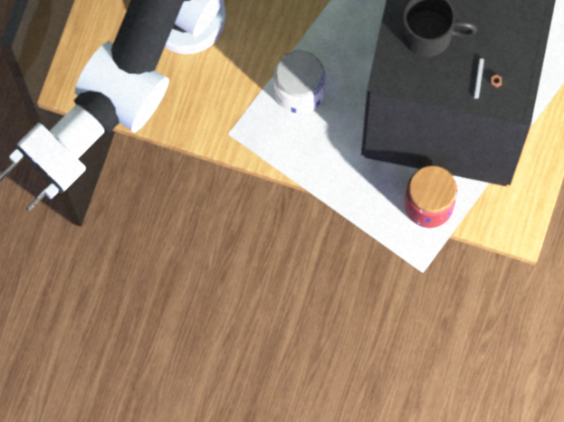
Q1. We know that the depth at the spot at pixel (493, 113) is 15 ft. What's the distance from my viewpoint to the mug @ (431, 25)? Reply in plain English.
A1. 15.1 ft from the camera.

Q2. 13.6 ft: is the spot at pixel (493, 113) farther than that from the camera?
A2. Yes

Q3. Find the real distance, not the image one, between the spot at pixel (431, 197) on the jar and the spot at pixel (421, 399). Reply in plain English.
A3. 4.1 ft

